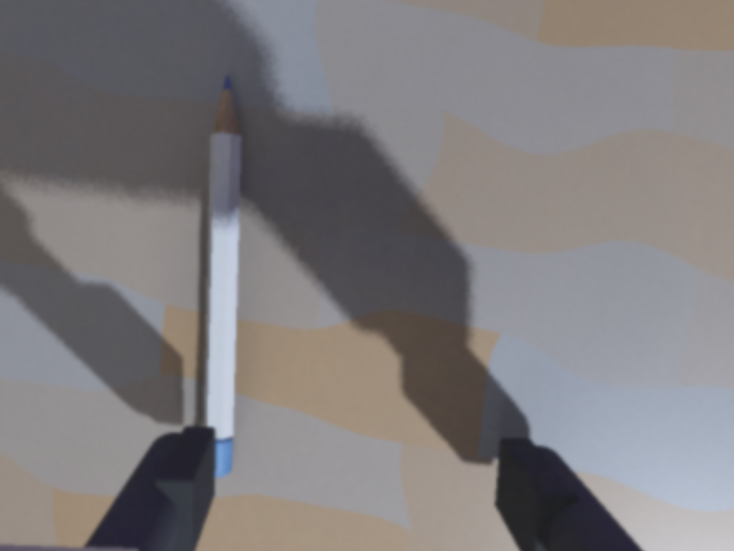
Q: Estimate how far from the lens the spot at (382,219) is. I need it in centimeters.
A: 16.3 centimetres
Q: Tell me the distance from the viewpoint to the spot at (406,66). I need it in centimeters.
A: 16.1 centimetres
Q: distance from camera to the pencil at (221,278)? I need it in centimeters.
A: 15.8 centimetres
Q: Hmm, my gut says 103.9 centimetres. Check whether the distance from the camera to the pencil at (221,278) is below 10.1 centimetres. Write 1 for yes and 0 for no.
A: 0
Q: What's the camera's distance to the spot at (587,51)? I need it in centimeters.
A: 16 centimetres
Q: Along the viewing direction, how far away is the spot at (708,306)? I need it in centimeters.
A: 16.1 centimetres
